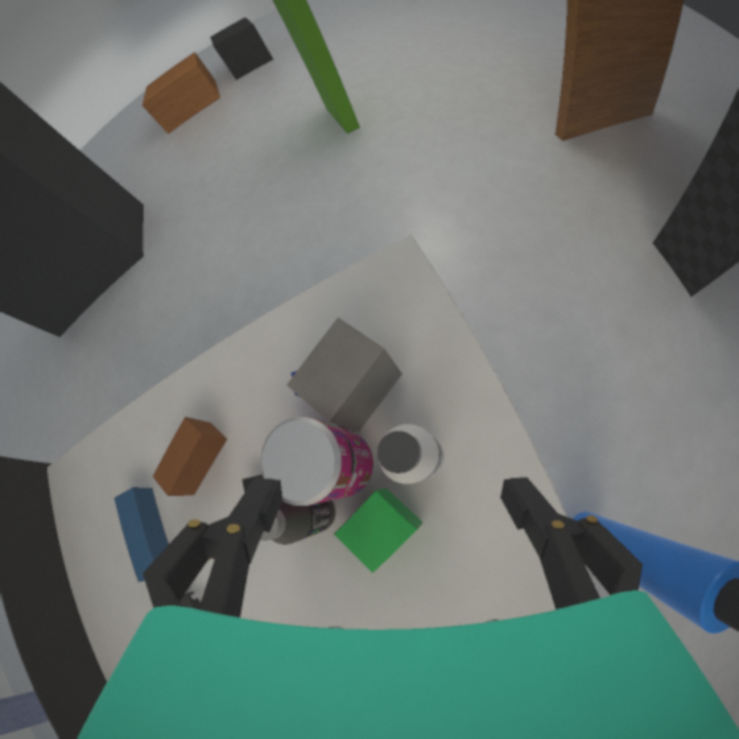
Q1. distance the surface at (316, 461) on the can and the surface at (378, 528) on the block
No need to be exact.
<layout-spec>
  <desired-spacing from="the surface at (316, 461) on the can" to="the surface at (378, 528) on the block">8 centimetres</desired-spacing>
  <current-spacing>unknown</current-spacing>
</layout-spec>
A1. 10 centimetres

